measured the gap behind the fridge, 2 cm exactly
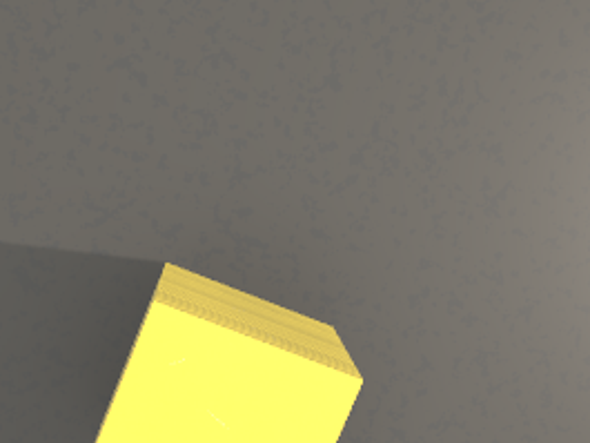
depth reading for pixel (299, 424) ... 19 cm
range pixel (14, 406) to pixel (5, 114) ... 8 cm
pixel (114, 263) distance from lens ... 23 cm
